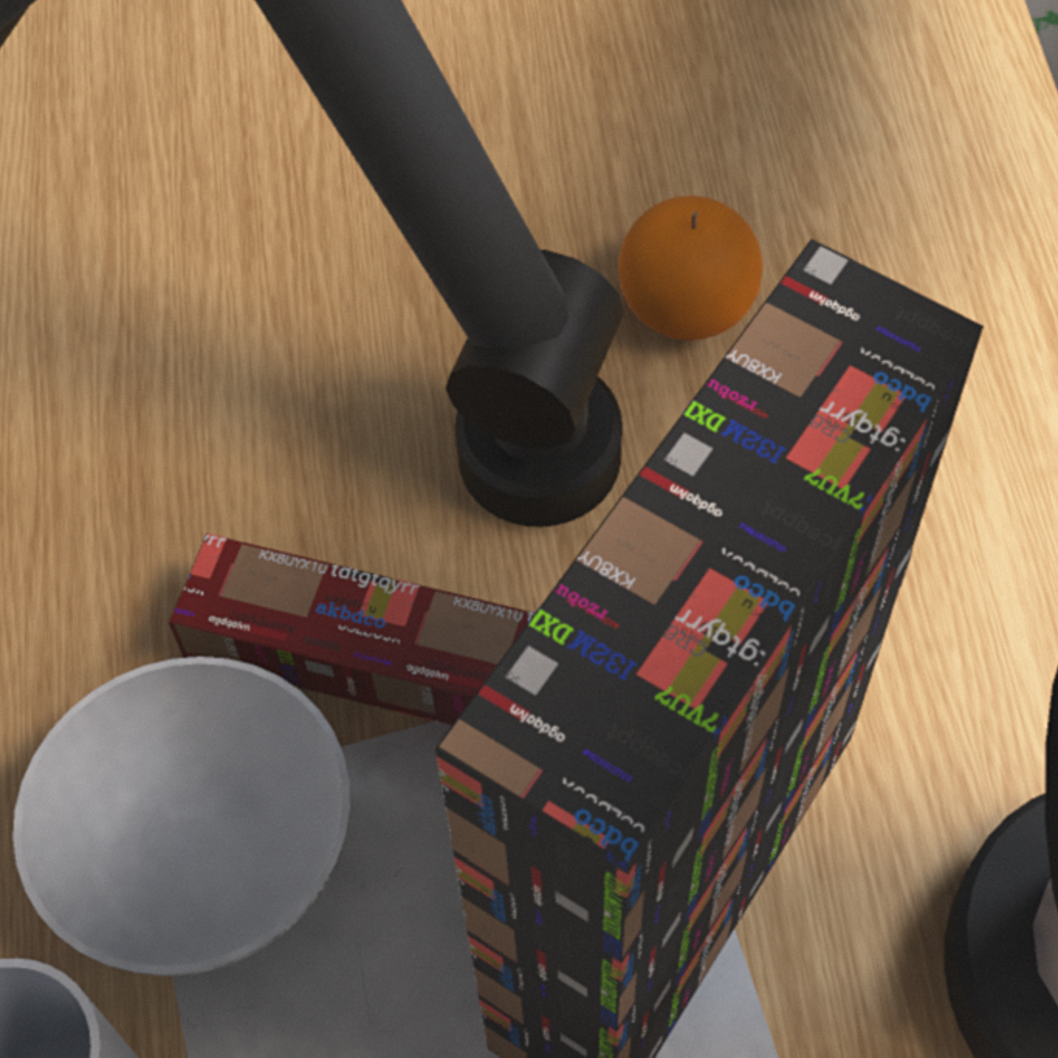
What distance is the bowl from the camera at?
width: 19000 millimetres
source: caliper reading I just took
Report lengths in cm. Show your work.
19000 millimetres can't be right, so I'll go by the picture.
Actual size ≈ 13.0 cm
Endpoints: (61, 937), (303, 695)
Size in pixels = √((303 - 61)² + (937 - 695)²) = 342 px
Focal length ≈ 1890 px
Distance = focal length × actual size / size in pixels = 1890 × 13.0 / 342 = 71.8 cm
